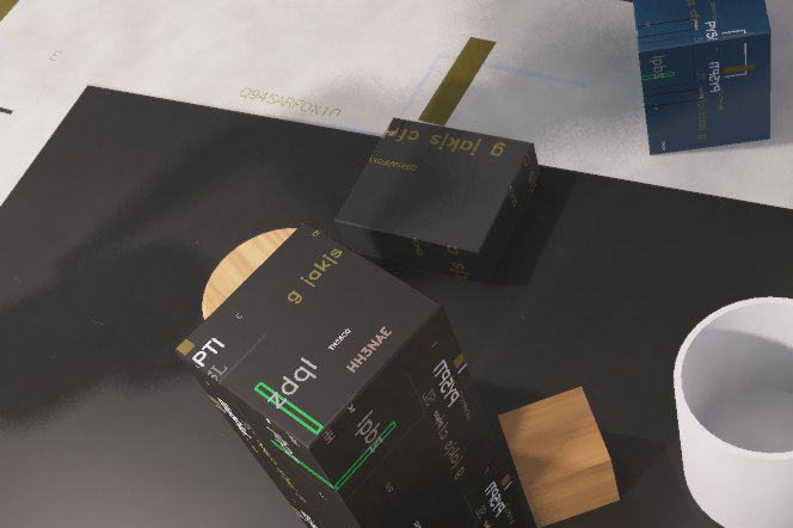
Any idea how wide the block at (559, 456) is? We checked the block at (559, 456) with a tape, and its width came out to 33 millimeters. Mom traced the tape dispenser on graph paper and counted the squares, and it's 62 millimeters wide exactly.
33 millimeters
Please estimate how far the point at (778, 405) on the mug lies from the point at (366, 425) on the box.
Roughly 200 millimeters
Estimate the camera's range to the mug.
Roughly 462 millimeters
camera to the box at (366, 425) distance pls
Roughly 326 millimeters
